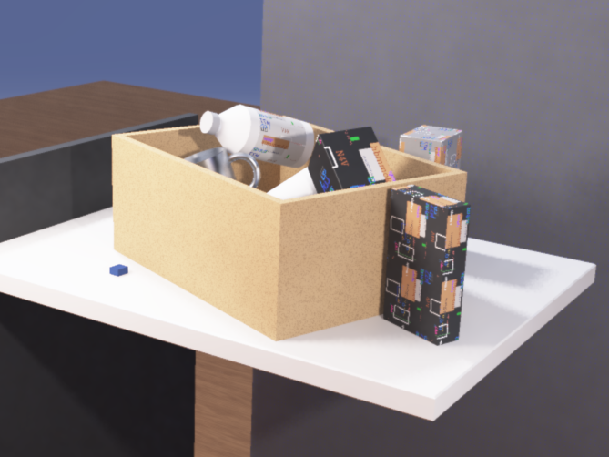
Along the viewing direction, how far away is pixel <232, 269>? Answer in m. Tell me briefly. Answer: The range from the camera to pixel <232, 269> is 1.38 metres.
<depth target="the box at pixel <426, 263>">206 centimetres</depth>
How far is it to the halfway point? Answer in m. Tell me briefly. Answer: Going by the figure you gave, it's 1.03 metres.
